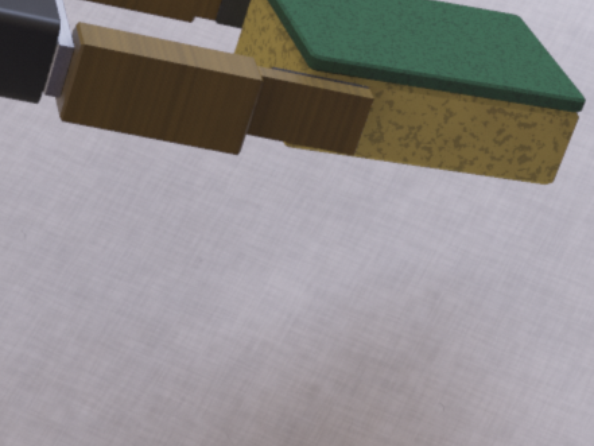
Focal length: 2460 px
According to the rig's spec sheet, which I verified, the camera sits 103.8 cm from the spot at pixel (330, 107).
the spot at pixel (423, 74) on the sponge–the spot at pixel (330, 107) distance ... 4.8 cm
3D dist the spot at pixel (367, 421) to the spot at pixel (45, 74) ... 26 cm
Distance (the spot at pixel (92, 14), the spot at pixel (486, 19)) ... 25.1 cm
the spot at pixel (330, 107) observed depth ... 103.8 cm
